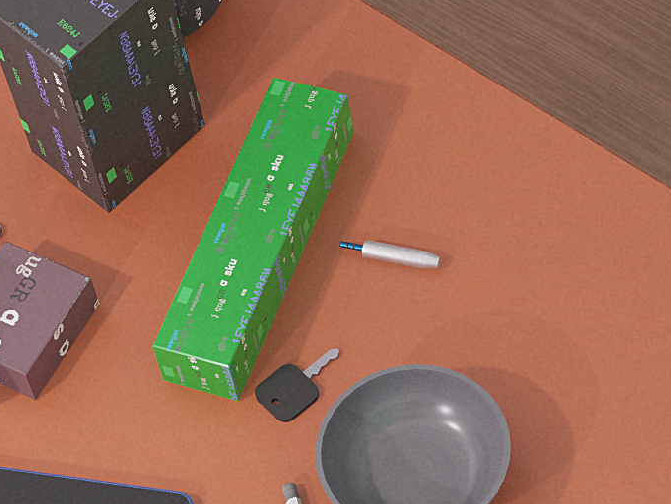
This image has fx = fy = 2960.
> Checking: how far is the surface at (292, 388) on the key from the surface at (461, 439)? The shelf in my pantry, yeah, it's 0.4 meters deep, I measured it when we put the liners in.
0.1 meters
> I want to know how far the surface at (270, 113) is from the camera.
1.62 meters
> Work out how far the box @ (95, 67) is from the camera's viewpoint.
1.55 meters
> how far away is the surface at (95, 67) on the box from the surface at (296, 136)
0.13 meters
